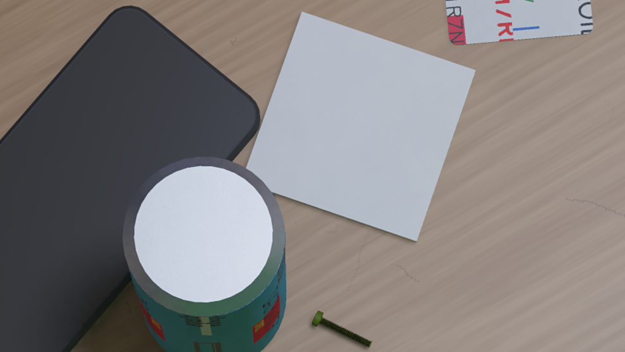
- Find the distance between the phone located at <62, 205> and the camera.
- Roughly 114 centimetres
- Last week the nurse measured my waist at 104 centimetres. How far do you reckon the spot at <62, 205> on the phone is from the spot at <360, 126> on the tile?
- Roughly 11 centimetres
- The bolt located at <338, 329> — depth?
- Roughly 113 centimetres
